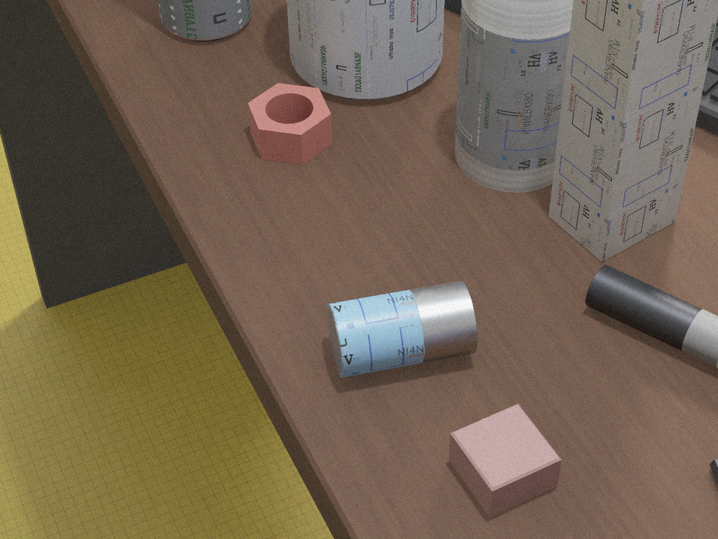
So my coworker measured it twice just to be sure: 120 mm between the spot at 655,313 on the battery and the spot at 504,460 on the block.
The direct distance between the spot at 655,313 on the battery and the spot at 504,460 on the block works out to 120 mm.
